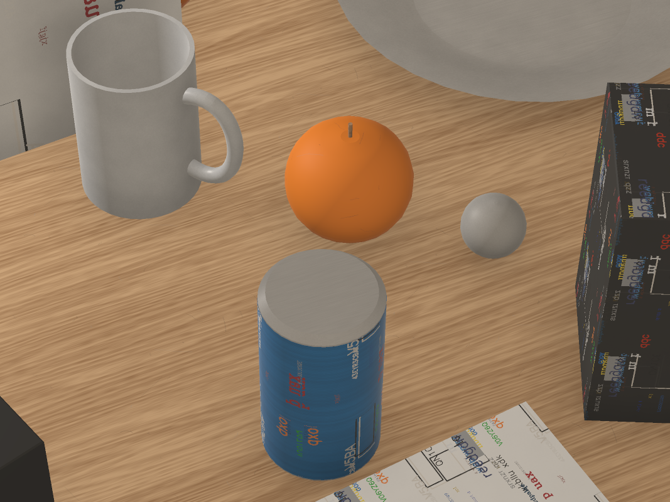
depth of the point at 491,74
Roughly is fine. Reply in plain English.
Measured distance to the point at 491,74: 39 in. The distance between the lens and the point at 491,74 is 39 in.
